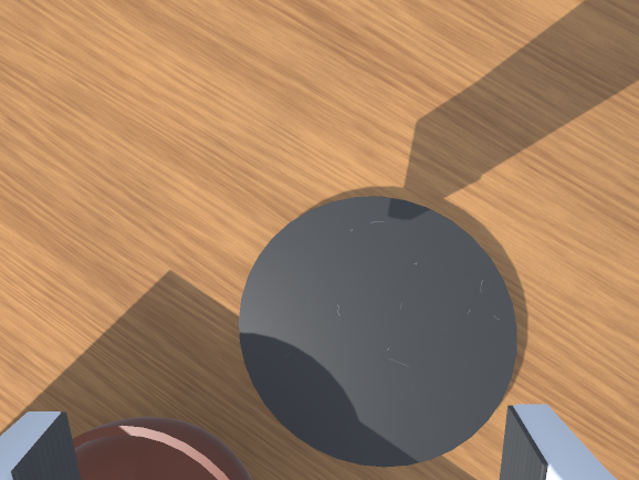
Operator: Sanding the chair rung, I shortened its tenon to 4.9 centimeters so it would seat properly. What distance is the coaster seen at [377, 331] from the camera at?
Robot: 14.6 centimeters
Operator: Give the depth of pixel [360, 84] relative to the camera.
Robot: 14.2 centimeters
